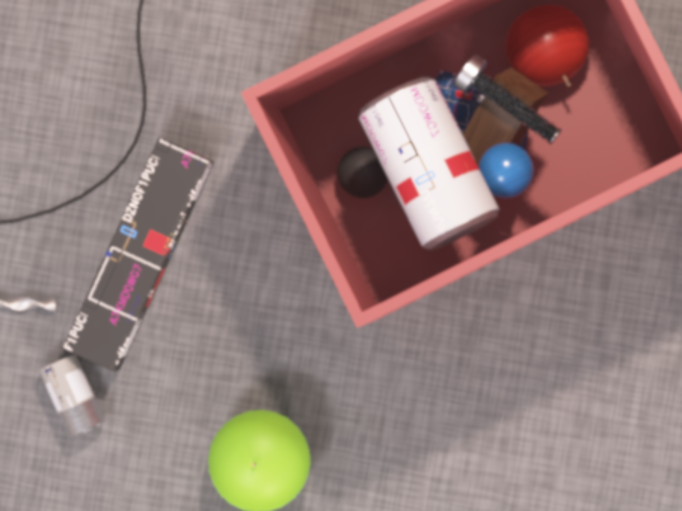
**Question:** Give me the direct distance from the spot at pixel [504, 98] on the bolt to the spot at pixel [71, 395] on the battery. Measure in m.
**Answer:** 0.45 m

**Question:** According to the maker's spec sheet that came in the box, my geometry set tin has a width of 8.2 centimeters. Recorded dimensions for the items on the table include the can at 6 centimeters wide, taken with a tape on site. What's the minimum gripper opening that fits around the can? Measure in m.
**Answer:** 0.06 m

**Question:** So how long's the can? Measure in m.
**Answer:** 0.12 m

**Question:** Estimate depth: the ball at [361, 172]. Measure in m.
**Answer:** 2.45 m

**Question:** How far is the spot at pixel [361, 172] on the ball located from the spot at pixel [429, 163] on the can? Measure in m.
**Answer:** 0.15 m

